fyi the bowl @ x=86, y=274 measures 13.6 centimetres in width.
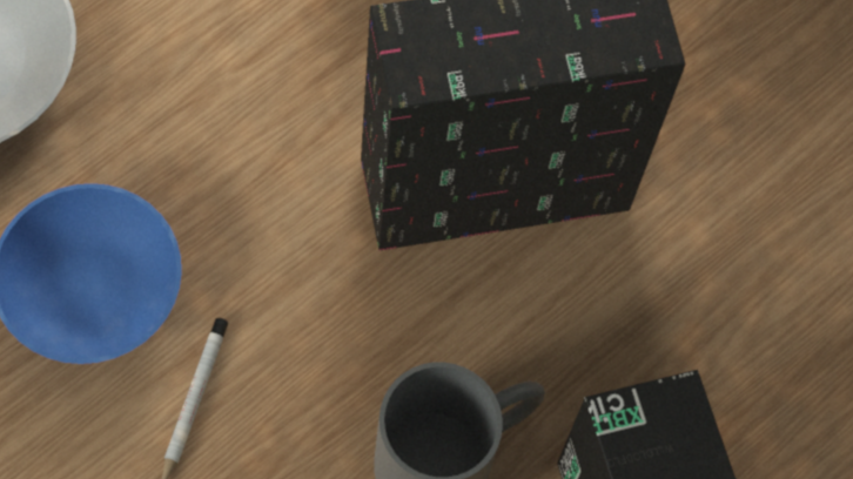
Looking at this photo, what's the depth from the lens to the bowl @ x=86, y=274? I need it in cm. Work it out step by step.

True size = 13.6 cm (given)
Edge pixels: (19, 340), (152, 207)
Size in the image = √((152 − 19)² + (340 − 207)²) = 188 px
Focal length ≈ 2000 px
Depth = focal length × true size / size in the image = 2000 × 13.6 / 188 = 144.7 cm
